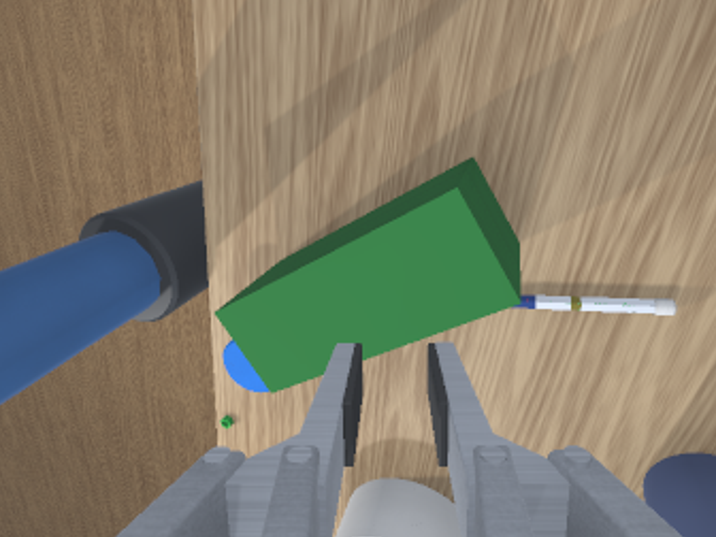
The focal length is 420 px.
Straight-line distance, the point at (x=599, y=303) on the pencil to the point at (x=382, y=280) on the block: 12.8 cm.
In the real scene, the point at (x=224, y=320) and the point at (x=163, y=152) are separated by 139.3 cm, point to point.
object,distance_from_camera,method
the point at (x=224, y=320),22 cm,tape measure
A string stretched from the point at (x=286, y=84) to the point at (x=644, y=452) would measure 29.9 cm.
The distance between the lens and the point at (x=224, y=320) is 22 cm.
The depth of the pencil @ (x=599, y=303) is 20.9 cm.
